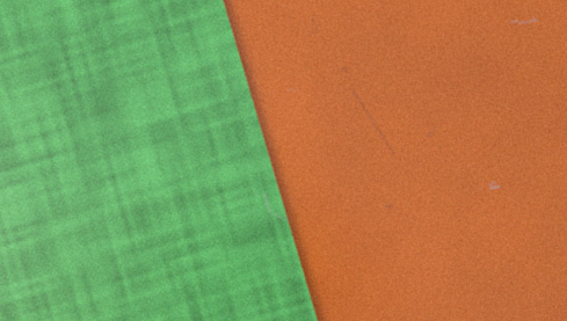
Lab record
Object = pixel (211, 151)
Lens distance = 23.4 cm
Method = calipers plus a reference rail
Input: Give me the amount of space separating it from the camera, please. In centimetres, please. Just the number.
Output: 23.4
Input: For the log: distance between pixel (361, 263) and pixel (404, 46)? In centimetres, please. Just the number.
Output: 7.7
